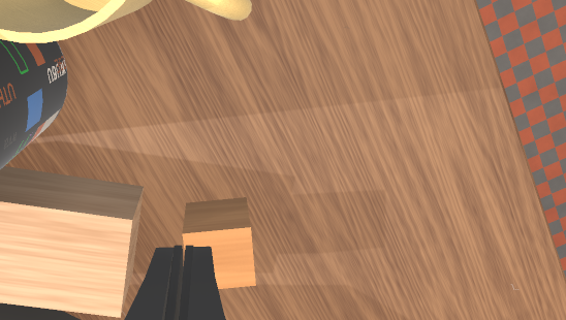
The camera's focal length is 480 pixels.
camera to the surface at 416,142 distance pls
27 cm
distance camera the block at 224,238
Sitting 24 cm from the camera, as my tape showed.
24 cm
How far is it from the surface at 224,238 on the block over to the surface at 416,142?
12 cm
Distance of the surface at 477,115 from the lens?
27 cm
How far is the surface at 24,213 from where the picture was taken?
22 cm
